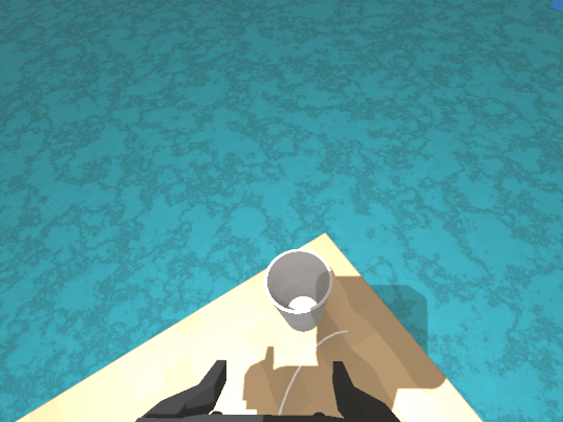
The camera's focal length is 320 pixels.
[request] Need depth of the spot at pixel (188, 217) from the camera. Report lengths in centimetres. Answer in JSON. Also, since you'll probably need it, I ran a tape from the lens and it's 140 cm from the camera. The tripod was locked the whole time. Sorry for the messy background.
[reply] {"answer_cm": 140}
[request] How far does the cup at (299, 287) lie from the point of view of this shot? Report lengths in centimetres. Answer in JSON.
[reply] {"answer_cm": 38.8}
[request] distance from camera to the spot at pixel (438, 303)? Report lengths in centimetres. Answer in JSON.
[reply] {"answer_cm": 107.5}
